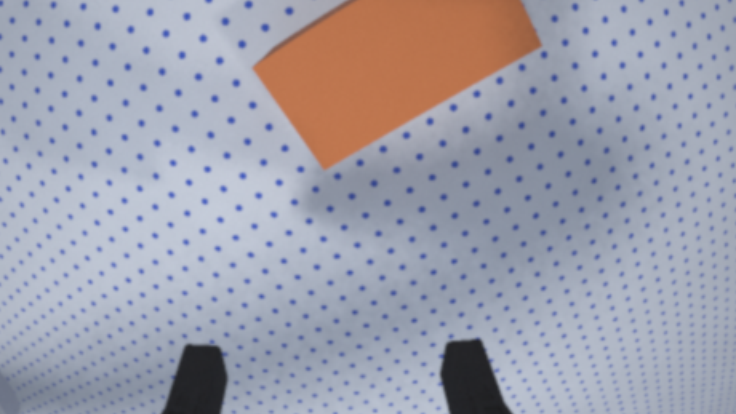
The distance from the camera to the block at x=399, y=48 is 10 centimetres.
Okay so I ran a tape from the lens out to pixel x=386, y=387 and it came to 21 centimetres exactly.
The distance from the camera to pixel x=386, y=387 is 21 centimetres.
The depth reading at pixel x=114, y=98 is 14 centimetres.
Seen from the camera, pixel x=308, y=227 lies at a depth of 17 centimetres.
